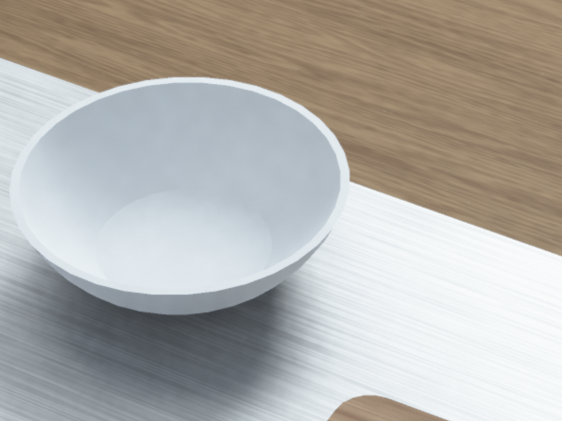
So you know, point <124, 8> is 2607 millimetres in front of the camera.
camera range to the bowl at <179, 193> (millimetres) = 1111
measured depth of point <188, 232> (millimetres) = 1092
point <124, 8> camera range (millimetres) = 2607
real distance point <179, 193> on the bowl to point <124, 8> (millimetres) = 1512
